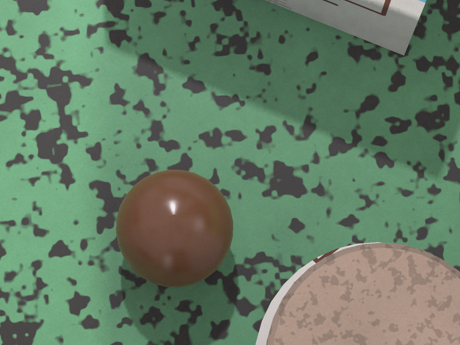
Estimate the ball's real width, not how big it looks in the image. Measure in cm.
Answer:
The width of the ball is 4.2 centimeters.
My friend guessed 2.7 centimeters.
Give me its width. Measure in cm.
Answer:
The width across the ball works out to 4.2 centimeters.
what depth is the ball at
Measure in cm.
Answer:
The range from the camera to the ball is 67 centimeters.
